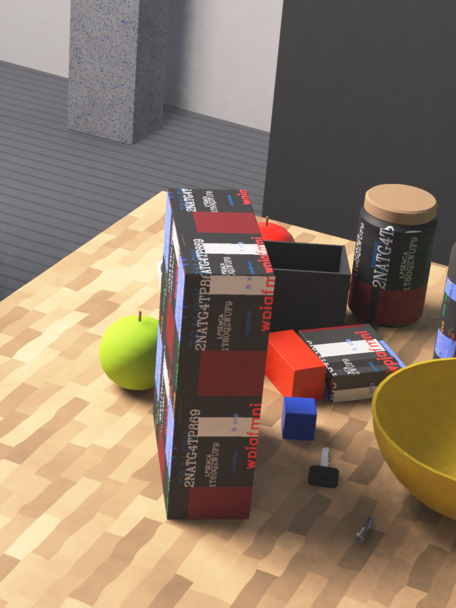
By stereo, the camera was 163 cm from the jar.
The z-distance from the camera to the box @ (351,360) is 153 cm.
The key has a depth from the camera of 138 cm.
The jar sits 163 cm from the camera.
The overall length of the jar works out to 18 cm.
